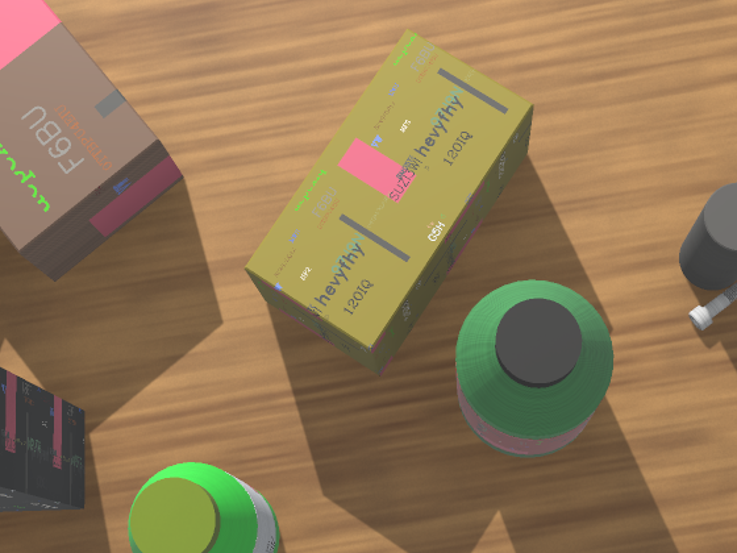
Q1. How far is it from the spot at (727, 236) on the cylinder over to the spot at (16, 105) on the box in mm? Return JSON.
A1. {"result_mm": 291}

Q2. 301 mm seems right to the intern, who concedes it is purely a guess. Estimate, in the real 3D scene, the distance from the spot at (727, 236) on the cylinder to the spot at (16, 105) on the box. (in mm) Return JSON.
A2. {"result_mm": 291}

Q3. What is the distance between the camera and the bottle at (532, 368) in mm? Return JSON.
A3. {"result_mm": 600}

